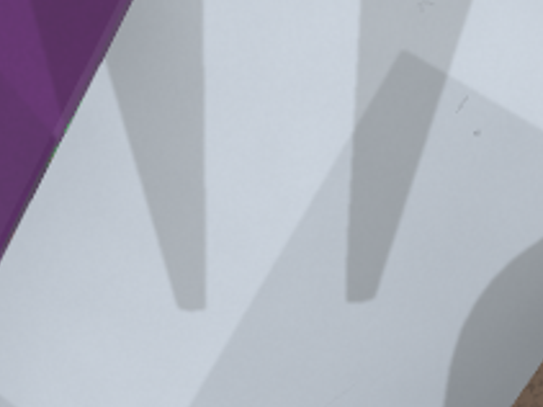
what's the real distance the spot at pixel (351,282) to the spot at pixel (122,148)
1.7 in
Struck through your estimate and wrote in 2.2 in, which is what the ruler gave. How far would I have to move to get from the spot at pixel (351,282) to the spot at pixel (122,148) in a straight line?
2.2 in
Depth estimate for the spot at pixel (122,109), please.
7.2 in
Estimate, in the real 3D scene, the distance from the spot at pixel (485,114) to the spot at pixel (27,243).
3.8 in
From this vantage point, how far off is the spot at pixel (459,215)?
7.6 in
